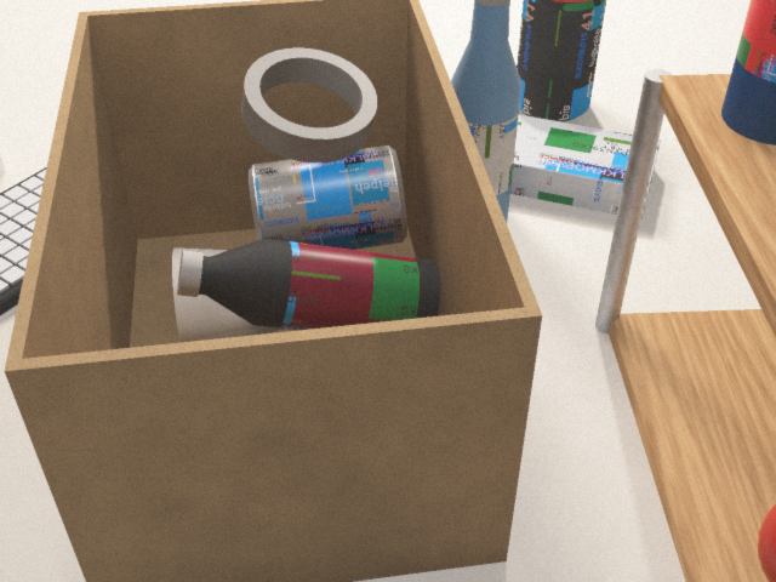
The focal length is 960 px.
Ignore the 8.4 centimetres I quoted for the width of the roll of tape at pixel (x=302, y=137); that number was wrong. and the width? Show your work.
Distance from the camera ≈ 69.1 cm
Endpoints: (242, 94), (374, 116)
Apparent span = √((374 - 242)² + (116 - 94)²) = 134 px
Real span = distance from the camera × apparent span / focal length = 69.1 × 134 / 960 = 9.6 cm
